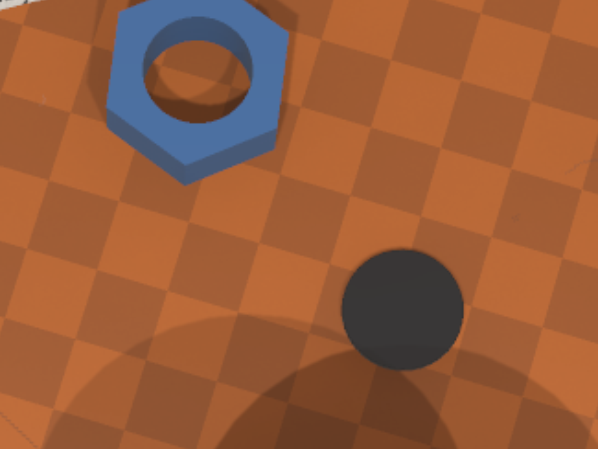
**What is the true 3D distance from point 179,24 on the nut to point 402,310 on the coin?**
2.7 in.

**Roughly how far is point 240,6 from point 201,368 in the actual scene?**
2.7 in.

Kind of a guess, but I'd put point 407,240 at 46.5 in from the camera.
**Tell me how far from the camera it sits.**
29.7 in.

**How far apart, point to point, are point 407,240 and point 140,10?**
2.6 in.

